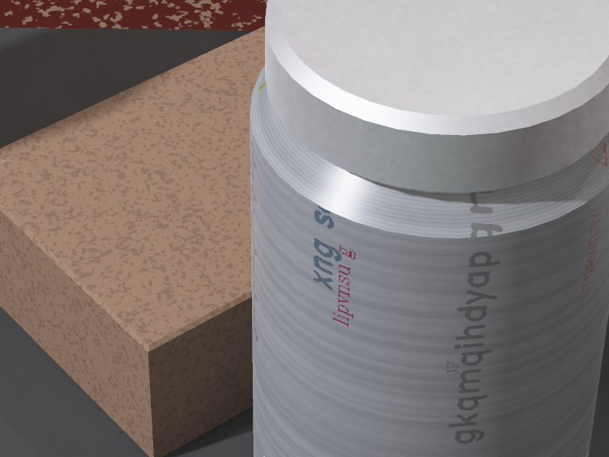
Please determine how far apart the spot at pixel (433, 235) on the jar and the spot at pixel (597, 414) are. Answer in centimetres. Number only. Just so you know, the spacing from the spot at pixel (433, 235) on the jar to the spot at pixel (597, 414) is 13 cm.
13
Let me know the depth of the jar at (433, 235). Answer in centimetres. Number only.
35.4
